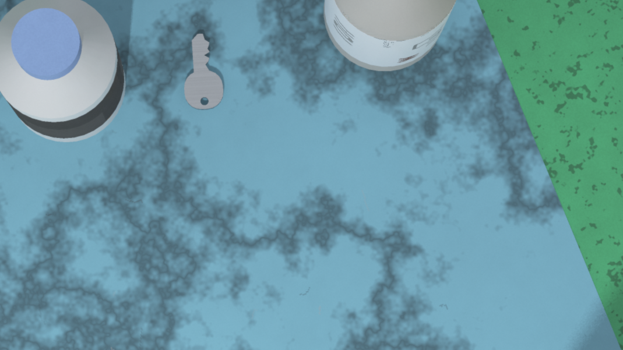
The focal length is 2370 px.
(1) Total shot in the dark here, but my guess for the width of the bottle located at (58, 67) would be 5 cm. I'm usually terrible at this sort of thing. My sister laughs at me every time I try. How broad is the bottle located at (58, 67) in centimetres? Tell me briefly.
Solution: I'd put it at 5.6 centimetres.
